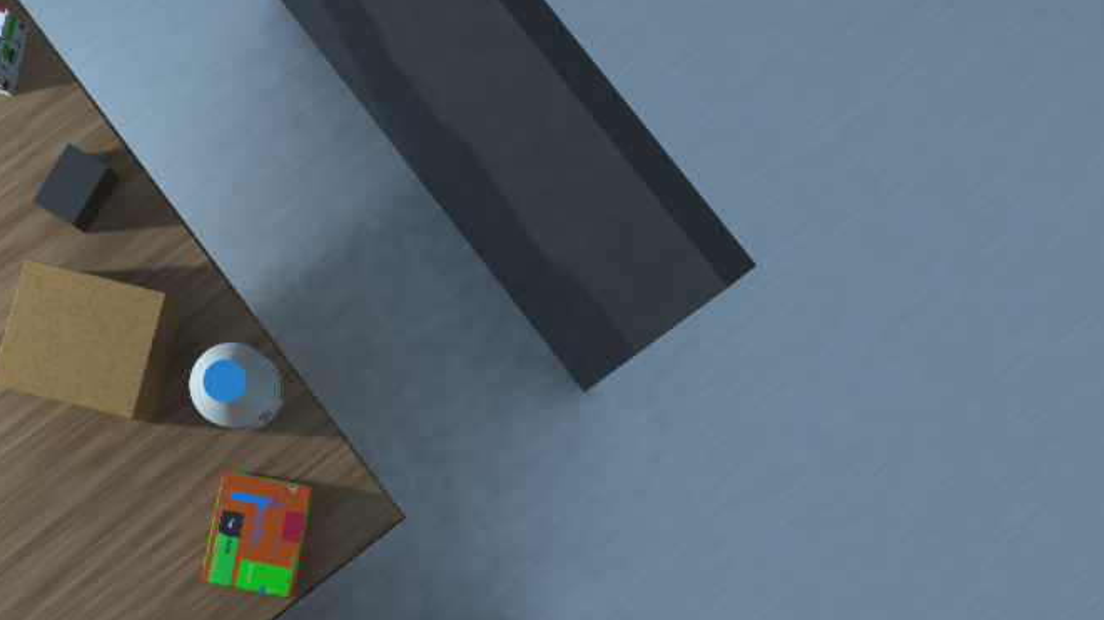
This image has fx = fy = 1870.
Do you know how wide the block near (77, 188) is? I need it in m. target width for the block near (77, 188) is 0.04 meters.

0.05

